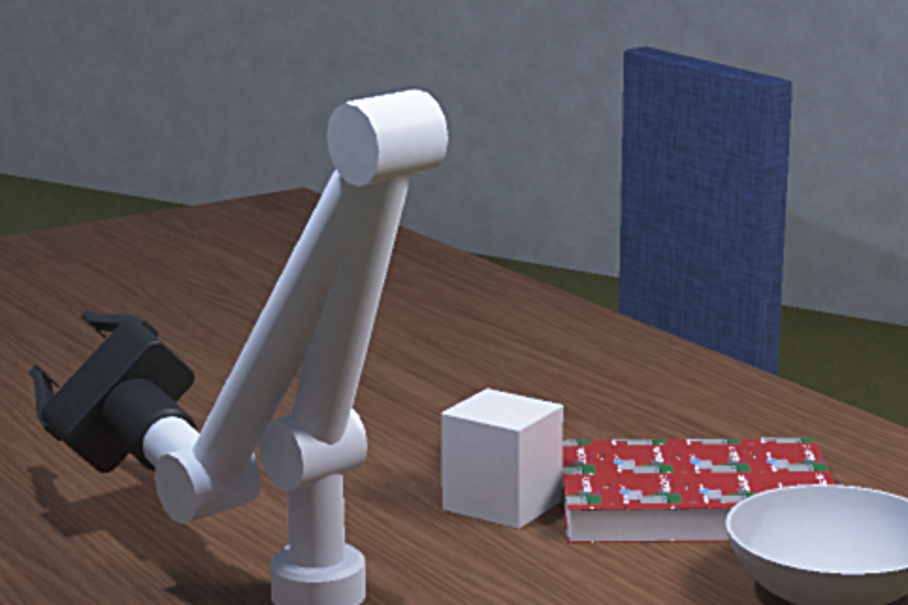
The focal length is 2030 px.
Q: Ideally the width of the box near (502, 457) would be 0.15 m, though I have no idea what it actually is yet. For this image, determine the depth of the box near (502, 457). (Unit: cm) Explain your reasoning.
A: Real size ≈ 9.7 cm
Edge pixels: (443, 458), (562, 458)
Size in the image = 562 - 443 = 119 px
Depth = focal length × real size / size in the image = 2030 × 9.7 / 119 = 165.5 cm
